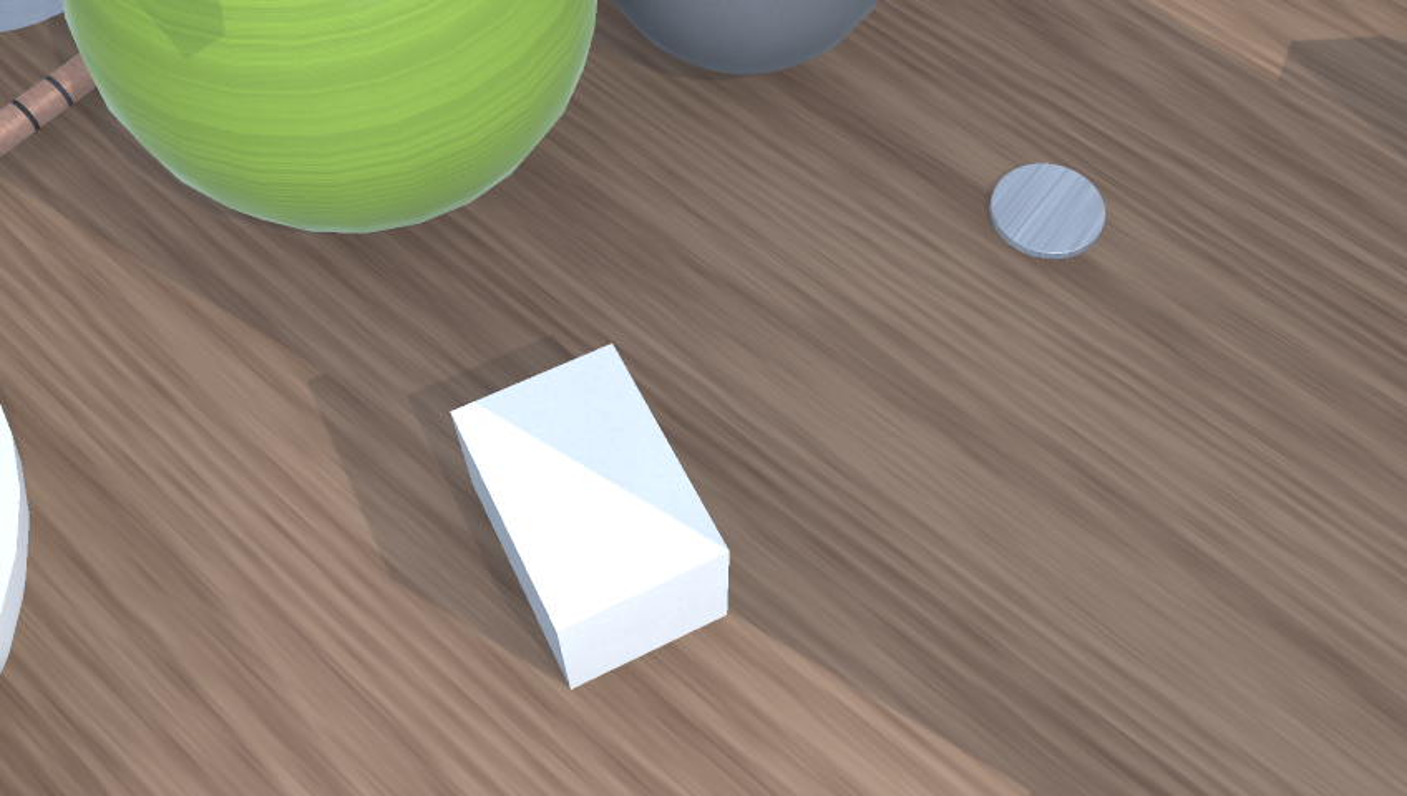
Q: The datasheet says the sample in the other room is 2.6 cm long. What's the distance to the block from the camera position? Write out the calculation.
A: Physical size ≈ 4.4 cm
Edges: (534, 377), (662, 645)
Apparent size = √((662 - 534)² + (645 - 377)²) = 297 px
Focal length ≈ 1440 px
Distance = focal length · physical size / apparent size = 1440 · 4.4 / 297 = 21.3 cm
